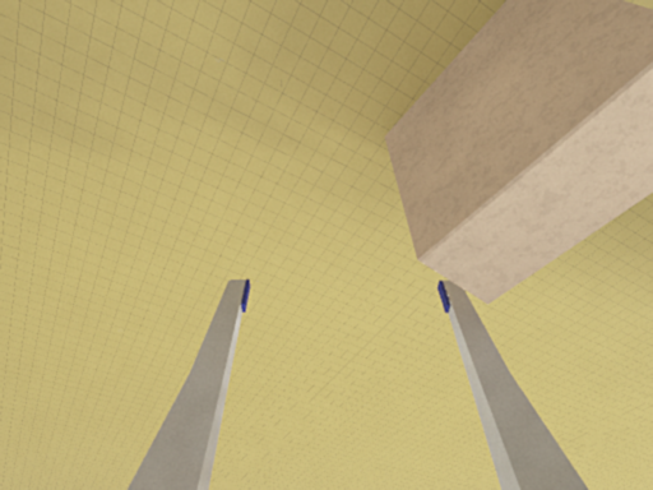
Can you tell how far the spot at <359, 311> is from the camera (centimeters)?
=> 27.5 cm.
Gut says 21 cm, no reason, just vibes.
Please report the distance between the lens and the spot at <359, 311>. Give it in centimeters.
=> 27.5 cm.
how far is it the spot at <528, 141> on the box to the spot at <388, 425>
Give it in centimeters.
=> 32.5 cm.
